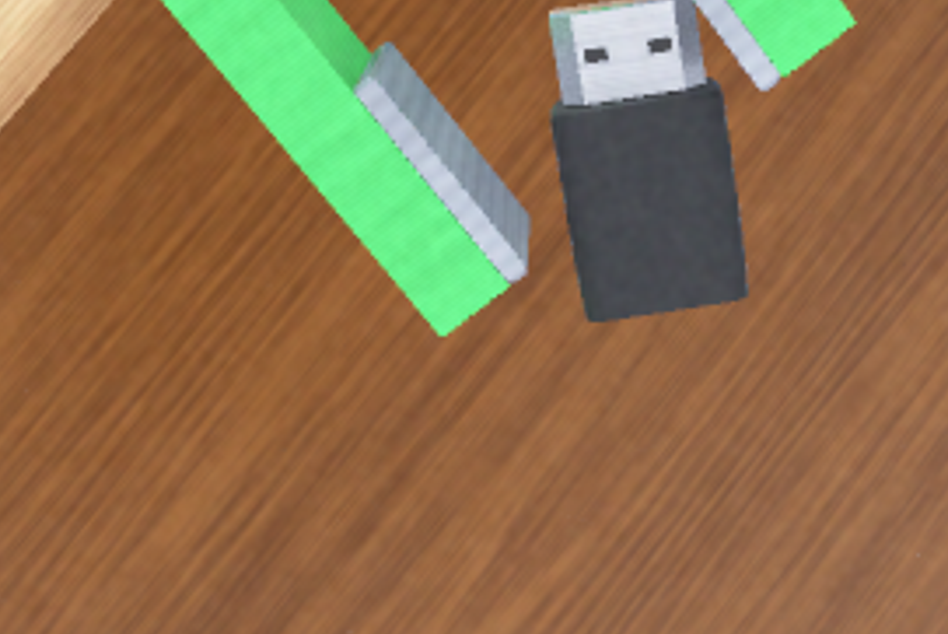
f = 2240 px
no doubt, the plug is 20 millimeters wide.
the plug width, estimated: 20 millimeters.
